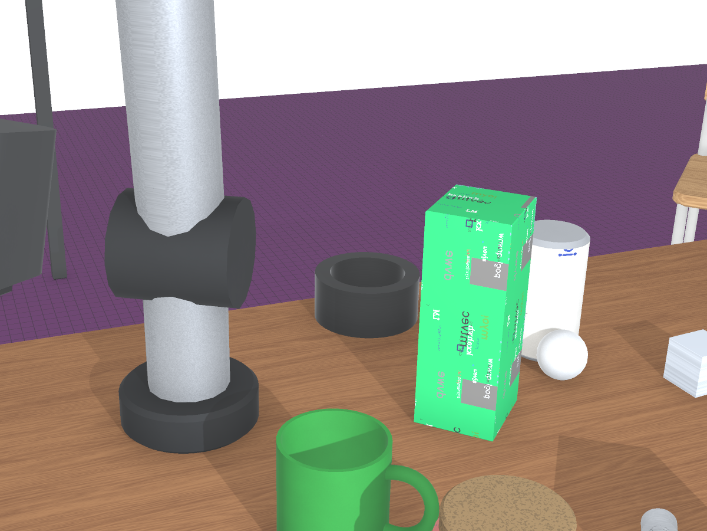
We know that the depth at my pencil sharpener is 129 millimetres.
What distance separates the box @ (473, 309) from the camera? The box @ (473, 309) sits about 812 millimetres away.
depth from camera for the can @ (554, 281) I'd say 941 millimetres.
